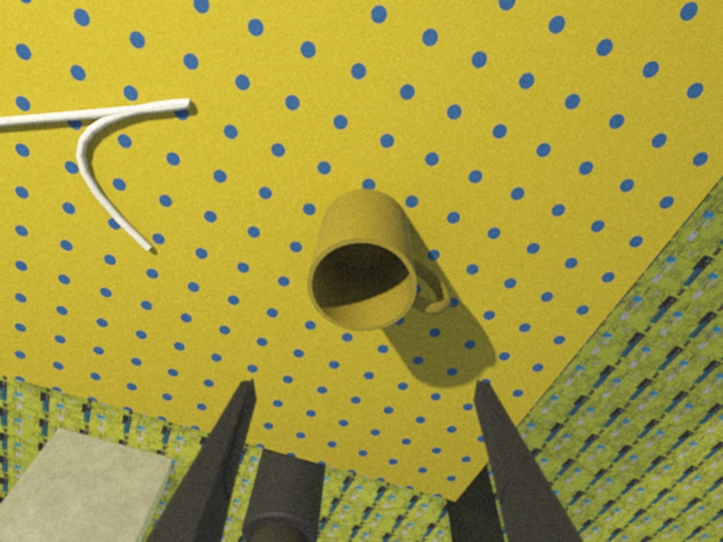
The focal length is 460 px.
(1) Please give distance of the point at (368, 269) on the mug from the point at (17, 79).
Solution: Straight line: 27.6cm.
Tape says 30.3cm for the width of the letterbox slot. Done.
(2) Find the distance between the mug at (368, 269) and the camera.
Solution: I'd estimate 36.7cm.
